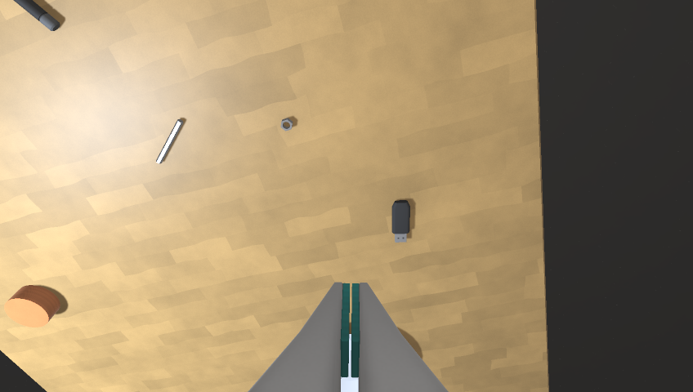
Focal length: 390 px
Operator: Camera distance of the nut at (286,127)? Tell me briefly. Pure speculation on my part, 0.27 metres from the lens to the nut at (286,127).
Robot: The nut at (286,127) sits about 0.35 metres away.
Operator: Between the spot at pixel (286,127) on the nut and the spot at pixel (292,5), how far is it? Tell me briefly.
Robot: ~0.1 metres
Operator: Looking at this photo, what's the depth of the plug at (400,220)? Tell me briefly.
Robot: 0.39 metres, roughly.
